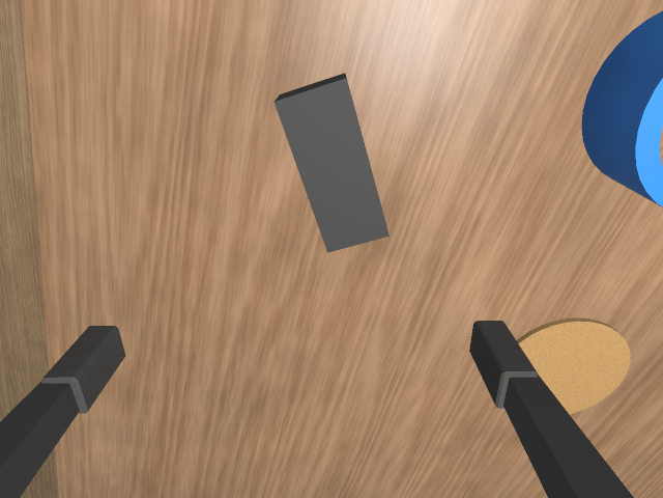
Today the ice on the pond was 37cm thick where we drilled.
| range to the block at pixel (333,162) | 22.2cm. |
